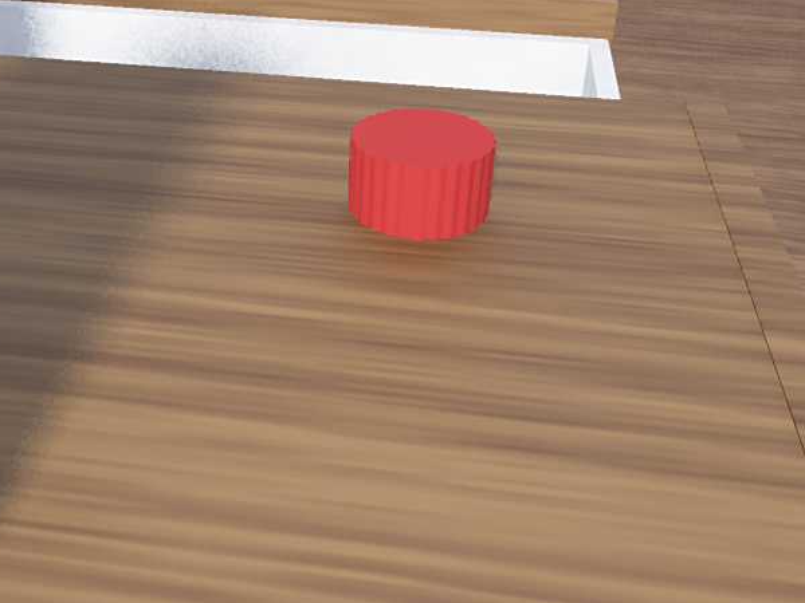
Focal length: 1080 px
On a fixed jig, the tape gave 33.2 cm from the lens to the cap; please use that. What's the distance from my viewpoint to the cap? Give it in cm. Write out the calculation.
Distance = 33.2 cm (your figure)
There's nothing to calculate: the depth is 33.2 cm.
